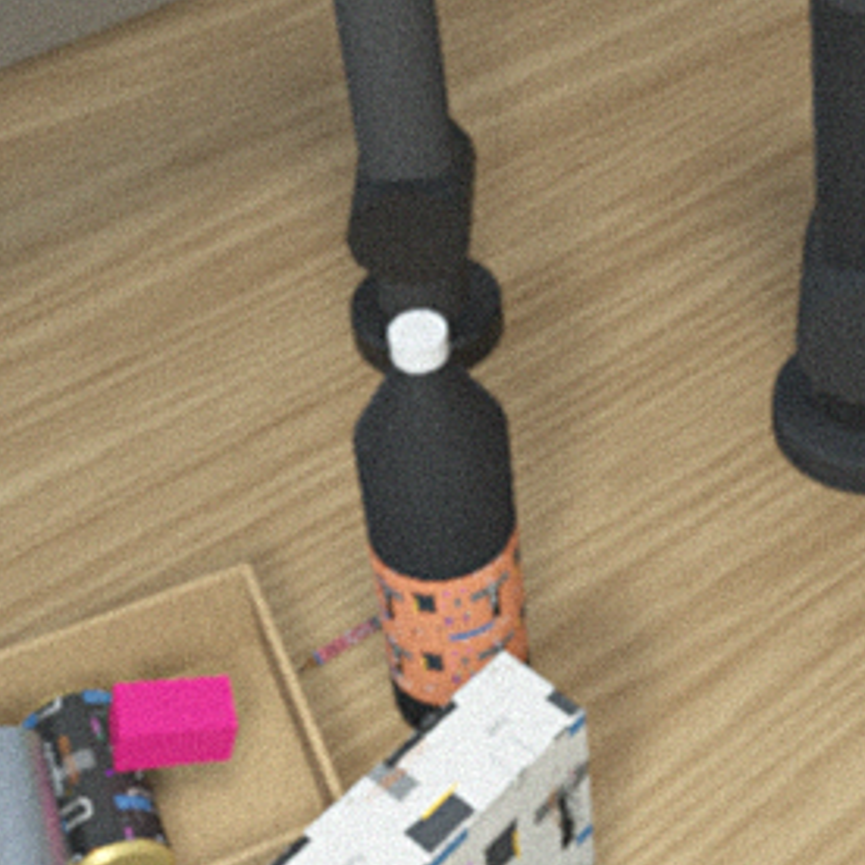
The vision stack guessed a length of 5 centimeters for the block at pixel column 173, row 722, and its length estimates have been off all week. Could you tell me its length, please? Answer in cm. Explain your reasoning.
Distance from the camera ~ 110.4 cm
Endpoints: (110, 728), (232, 717)
Size in pixels = sqrt((232 - 110)**2 + (728 - 717)**2) = 122 px
Focal length ~ 1920 px
Physical size = distance from the camera * size in pixels / focal length = 110.4 * 122 / 1920 = 7.0 cm
